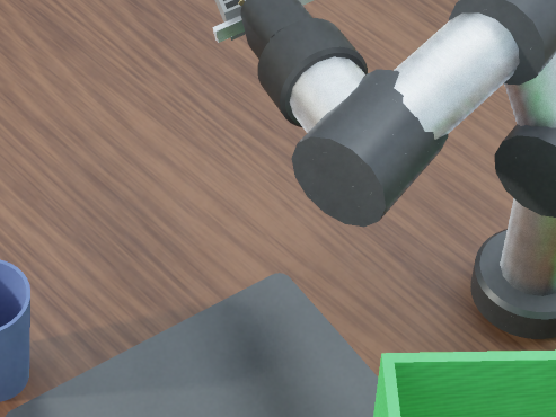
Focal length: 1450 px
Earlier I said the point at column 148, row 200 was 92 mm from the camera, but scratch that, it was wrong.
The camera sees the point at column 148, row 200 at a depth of 1307 mm.
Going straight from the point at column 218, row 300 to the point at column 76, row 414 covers 160 mm.
